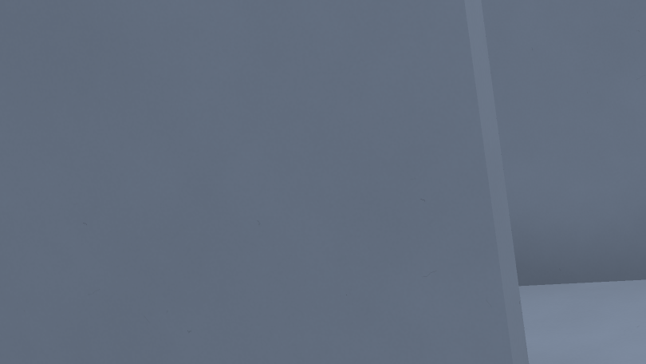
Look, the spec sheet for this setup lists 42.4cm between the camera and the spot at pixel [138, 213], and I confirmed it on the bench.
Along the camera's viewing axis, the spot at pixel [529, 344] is 61cm out.
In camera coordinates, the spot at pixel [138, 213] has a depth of 42.4cm.
